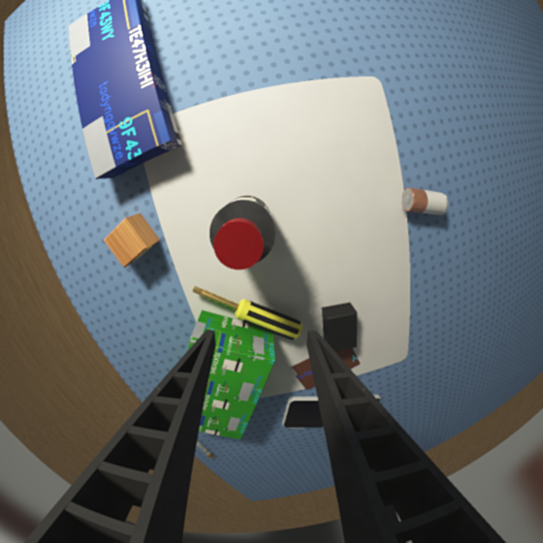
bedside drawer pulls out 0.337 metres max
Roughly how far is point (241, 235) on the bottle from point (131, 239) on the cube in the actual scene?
0.14 metres.
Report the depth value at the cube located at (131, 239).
0.224 metres.
